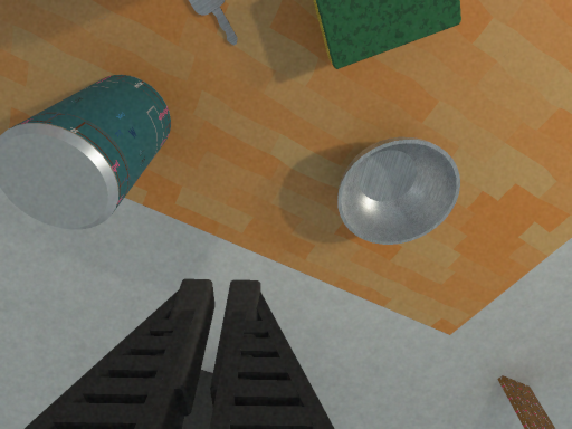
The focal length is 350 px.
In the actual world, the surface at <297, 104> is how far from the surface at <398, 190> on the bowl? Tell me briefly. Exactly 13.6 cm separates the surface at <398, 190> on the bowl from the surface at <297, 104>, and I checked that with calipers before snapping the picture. 13.6 cm
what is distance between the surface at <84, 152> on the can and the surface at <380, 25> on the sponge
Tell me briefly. Straight line: 21.3 cm.
